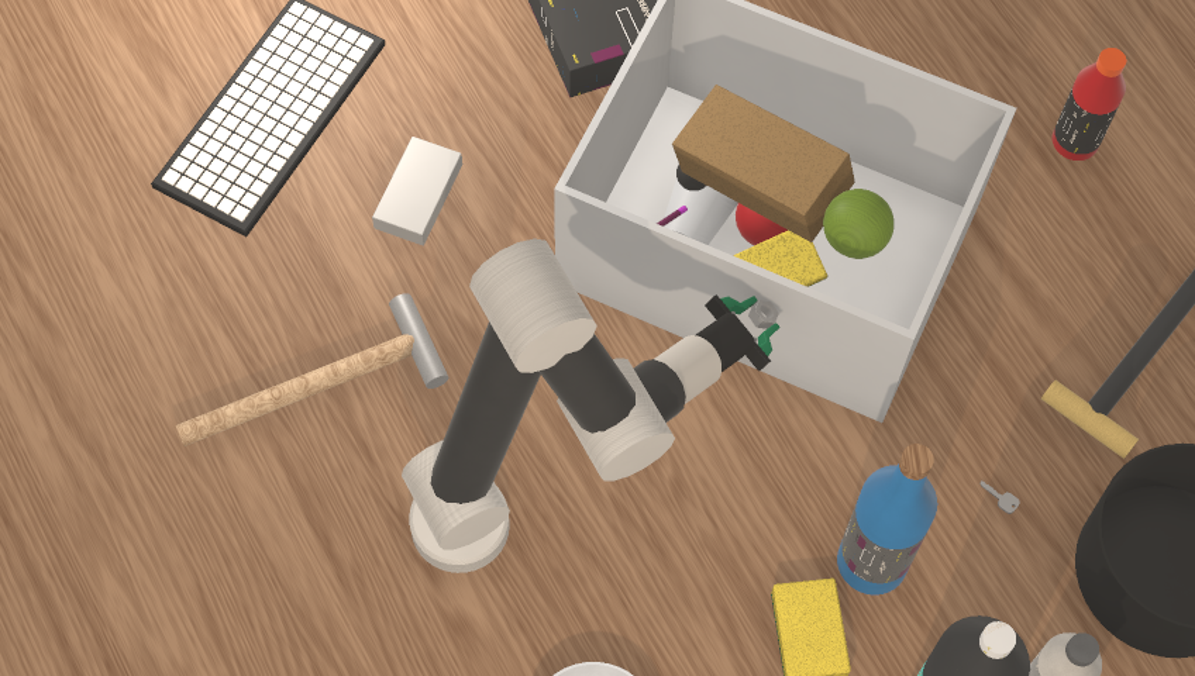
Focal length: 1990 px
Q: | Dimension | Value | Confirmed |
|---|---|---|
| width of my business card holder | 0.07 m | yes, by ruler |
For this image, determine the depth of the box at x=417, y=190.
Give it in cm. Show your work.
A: Physical size ≈ 6.6 cm
Edge pixels: (392, 178), (443, 202)
Size in the image = √((443 - 392)² + (202 - 178)²) = 56 px
Depth = focal length · physical size / size in the image = 1990 · 6.6 / 56 = 234.5 cm
